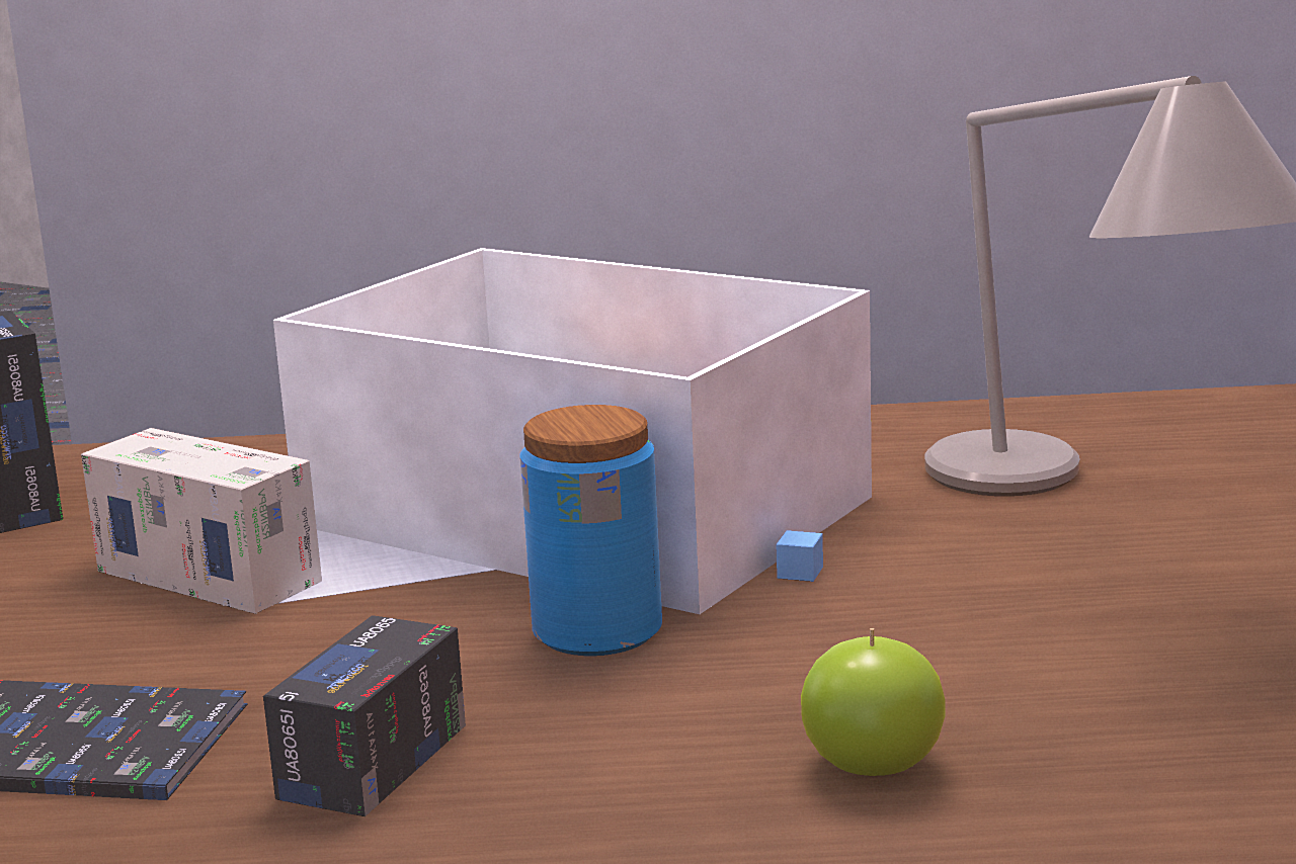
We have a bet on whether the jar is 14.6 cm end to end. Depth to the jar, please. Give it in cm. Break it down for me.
True span ≈ 16.6 cm
Edges: (584, 404), (596, 654)
Span in the image = √((596 - 584)² + (654 - 404)²) = 250 px
Focal length ≈ 1940 px
Depth = focal length × true span / span in the image = 1940 × 16.6 / 250 = 128.8 cm
